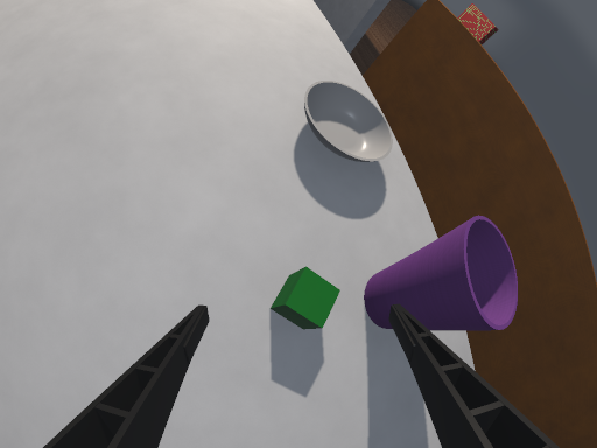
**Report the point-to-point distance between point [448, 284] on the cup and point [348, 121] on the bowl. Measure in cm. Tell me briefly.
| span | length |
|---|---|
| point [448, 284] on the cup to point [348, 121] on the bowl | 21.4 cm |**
Using the given value, 21.4 cm.

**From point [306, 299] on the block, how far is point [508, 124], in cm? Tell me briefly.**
Straight line: 51.7 cm.

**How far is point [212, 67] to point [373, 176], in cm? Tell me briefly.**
20.4 cm

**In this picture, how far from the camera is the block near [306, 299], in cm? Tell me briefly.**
17.3 cm from the camera.

